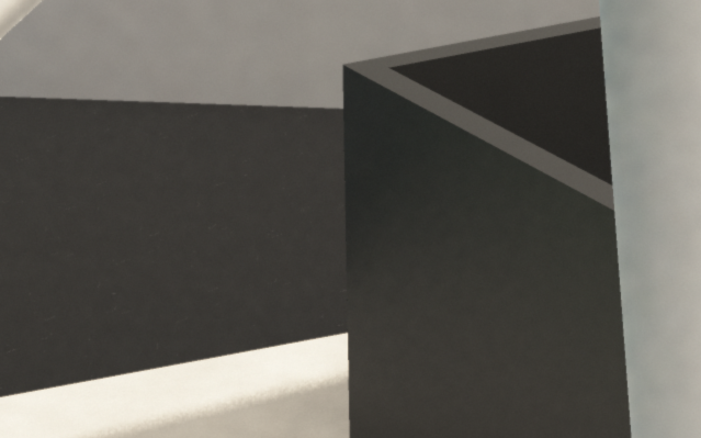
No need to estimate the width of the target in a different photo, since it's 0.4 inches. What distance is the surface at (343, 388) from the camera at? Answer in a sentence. That's 52.1 inches.
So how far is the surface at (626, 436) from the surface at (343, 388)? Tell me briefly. Around 10.9 inches, point to point.
